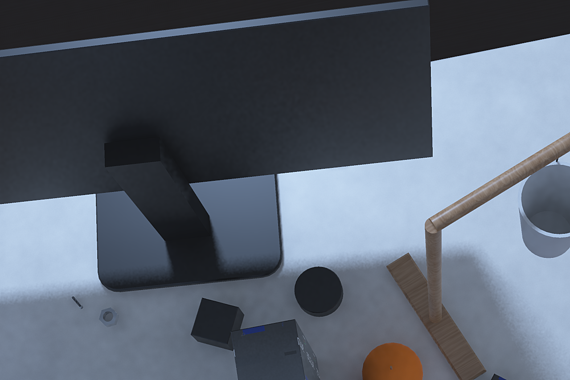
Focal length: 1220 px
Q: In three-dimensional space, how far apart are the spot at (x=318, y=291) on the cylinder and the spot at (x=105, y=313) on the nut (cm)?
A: About 25.3 centimetres
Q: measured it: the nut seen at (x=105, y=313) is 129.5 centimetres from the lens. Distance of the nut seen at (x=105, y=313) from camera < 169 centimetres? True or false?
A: True
